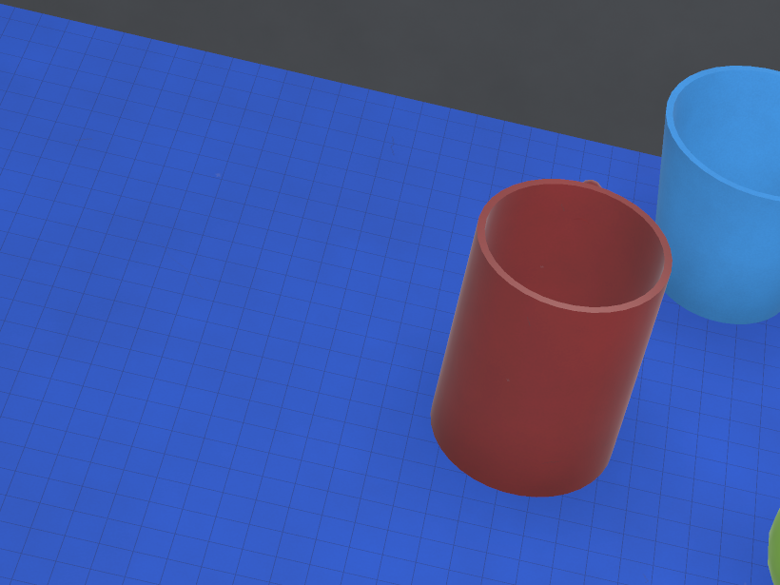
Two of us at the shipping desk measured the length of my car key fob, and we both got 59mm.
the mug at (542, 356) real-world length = 126mm
